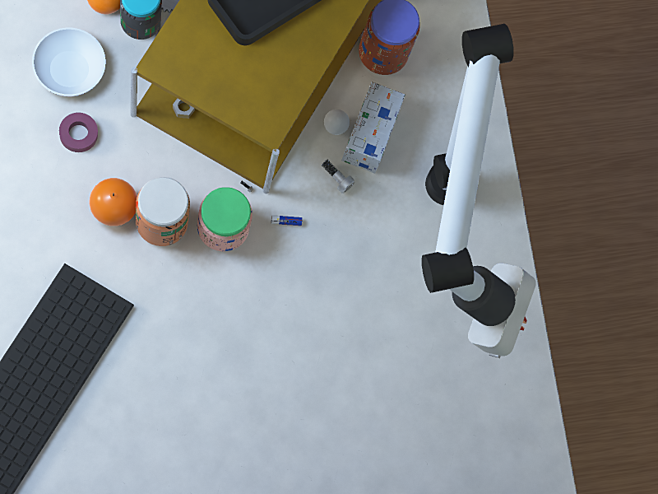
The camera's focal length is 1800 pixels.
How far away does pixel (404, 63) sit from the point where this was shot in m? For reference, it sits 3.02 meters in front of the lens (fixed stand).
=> 3.02 meters
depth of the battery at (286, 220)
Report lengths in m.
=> 2.94 meters
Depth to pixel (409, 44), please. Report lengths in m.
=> 2.92 meters
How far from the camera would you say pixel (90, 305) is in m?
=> 2.86 meters
